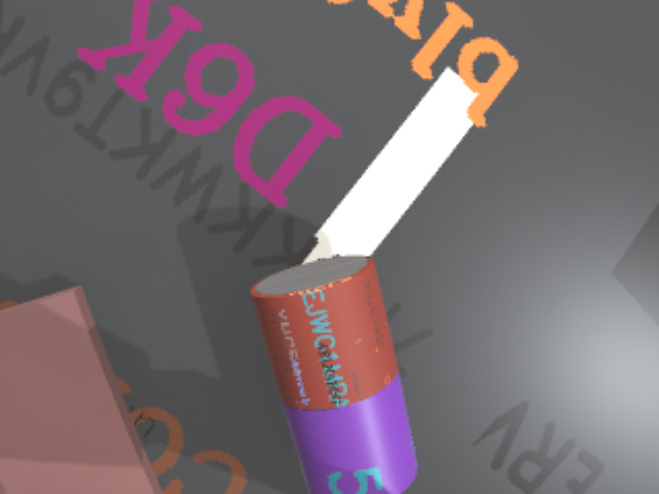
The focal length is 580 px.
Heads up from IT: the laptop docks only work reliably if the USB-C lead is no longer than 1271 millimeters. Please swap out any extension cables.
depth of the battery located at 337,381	108 millimeters
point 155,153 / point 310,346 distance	55 millimeters
